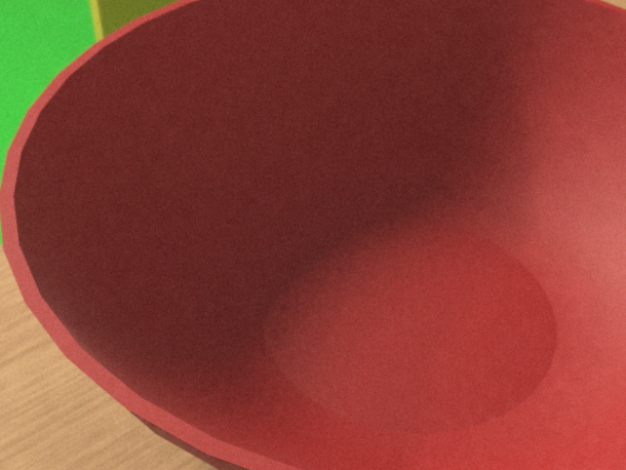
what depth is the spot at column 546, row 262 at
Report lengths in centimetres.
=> 24.5
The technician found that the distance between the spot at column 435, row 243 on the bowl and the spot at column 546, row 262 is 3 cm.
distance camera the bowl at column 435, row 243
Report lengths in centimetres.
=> 23.9
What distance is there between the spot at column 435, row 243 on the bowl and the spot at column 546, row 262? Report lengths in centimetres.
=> 3
